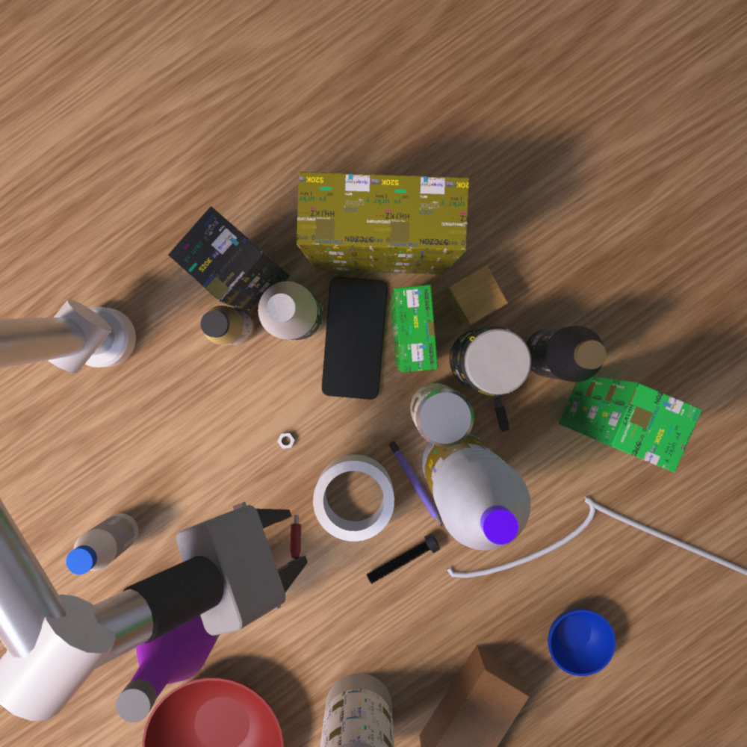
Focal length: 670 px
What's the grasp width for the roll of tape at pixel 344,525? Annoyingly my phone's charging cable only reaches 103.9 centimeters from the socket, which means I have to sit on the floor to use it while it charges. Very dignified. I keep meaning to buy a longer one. Looks like 10 centimeters.
